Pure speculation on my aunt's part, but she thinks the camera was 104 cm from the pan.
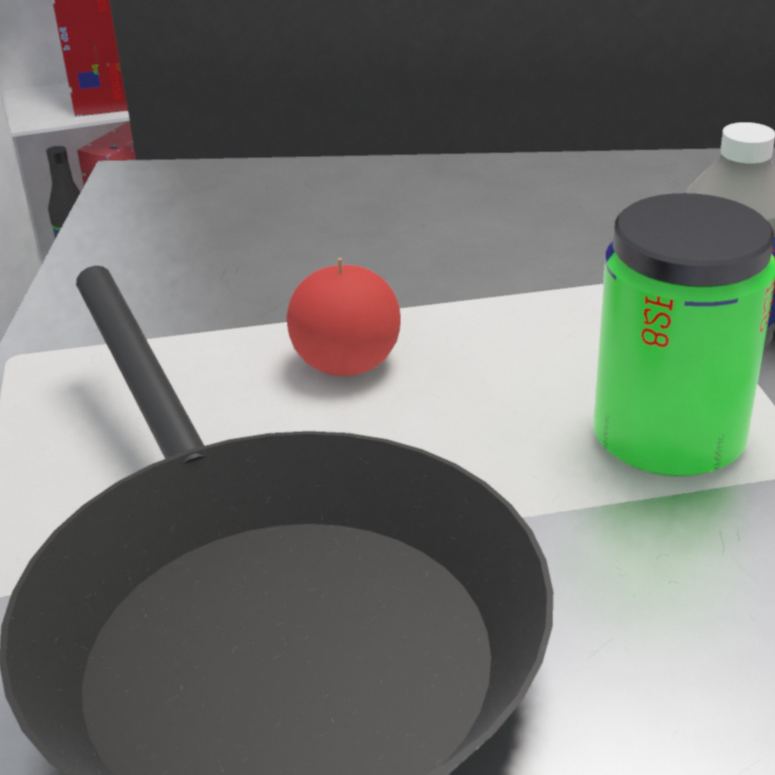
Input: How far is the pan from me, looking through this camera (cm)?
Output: 58 cm
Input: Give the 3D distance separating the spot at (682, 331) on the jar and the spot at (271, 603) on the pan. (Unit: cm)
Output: 24 cm
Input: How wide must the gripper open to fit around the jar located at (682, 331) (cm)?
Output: 8 cm
